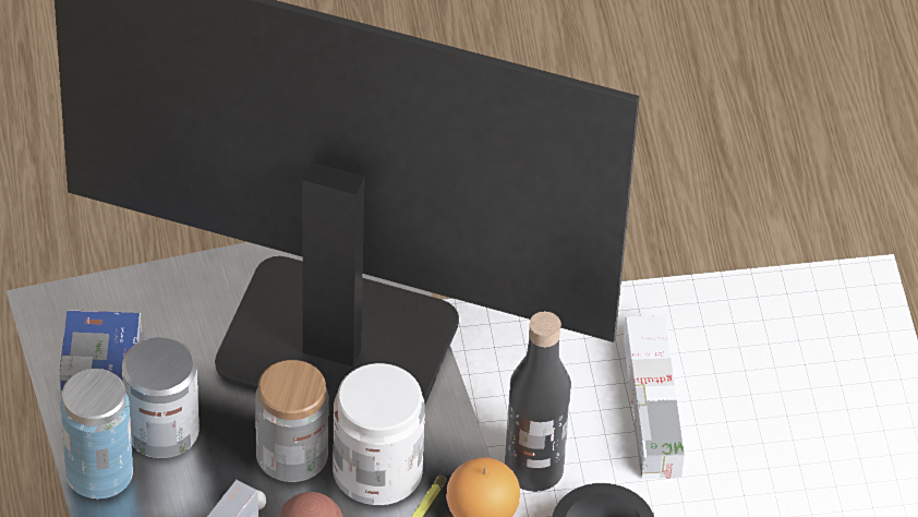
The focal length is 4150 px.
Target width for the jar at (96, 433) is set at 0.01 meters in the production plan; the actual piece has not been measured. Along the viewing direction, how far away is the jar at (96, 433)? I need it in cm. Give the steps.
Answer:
Physical size ≈ 6.6 cm
Edge pixels: (63, 435), (130, 431)
Size in the image = √((130 - 63)² + (435 - 431)²) = 67 px
Distance from the camera = focal length × physical size / size in the image = 4150 × 6.6 / 67 = 408.8 cm
